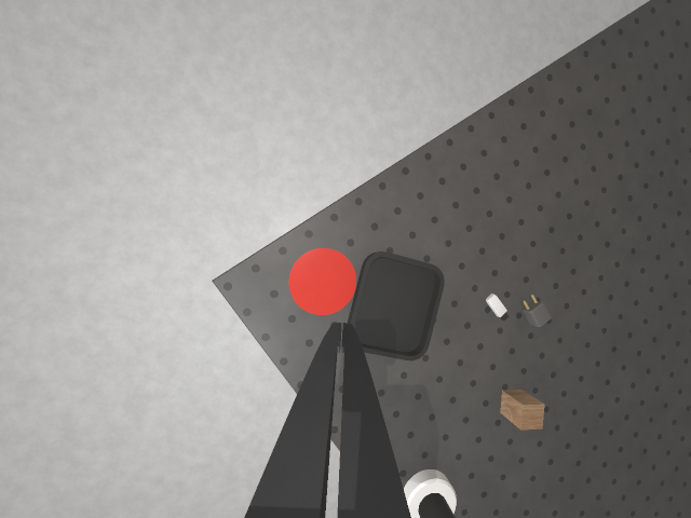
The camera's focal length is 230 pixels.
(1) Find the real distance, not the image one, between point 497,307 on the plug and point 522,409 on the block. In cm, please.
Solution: Roughly 16.5 centimeters
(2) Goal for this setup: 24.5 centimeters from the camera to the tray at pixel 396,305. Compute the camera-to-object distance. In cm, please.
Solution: Roughly 37.6 centimeters
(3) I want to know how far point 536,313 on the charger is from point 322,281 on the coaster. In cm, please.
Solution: Roughly 36.8 centimeters
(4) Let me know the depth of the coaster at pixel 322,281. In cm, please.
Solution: Roughly 35.4 centimeters
